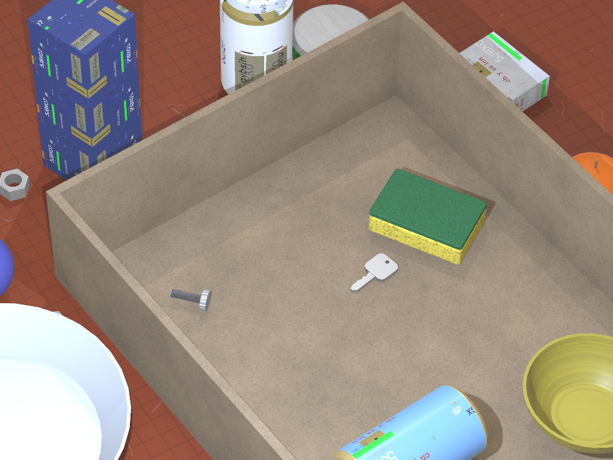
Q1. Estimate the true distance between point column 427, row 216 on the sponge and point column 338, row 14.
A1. approximately 27 centimeters

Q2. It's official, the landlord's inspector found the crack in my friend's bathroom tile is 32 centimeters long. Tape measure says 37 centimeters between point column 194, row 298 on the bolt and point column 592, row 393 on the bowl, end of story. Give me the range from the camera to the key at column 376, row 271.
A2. approximately 211 centimeters

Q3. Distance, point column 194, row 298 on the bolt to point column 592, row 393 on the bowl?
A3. 37 centimeters

